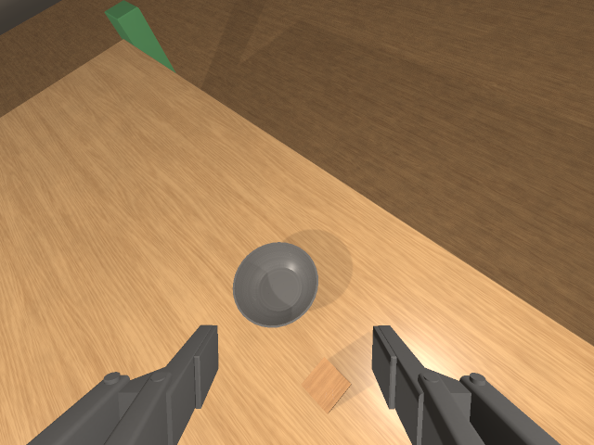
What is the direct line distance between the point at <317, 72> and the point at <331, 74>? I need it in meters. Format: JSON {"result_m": 0.097}
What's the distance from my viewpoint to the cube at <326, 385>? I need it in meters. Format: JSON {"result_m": 0.373}
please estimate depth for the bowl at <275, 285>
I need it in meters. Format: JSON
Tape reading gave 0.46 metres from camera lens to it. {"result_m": 0.46}
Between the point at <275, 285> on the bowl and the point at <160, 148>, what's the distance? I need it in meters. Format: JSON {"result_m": 0.423}
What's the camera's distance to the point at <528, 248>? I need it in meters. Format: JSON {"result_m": 1.128}
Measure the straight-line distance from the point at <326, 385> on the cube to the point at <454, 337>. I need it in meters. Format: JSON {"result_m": 0.179}
